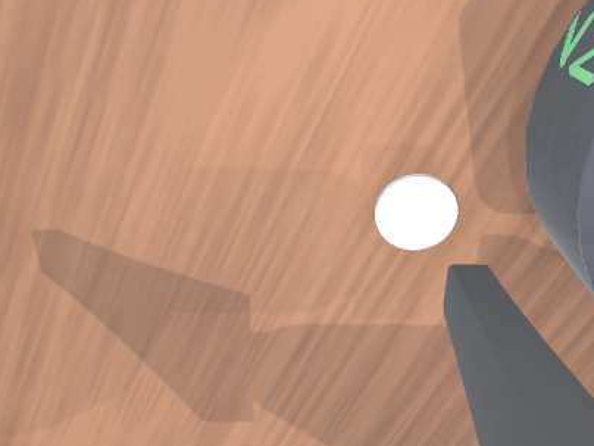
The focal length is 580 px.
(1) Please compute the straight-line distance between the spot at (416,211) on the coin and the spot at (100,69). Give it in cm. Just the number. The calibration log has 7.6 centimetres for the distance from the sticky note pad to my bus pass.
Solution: 7.3
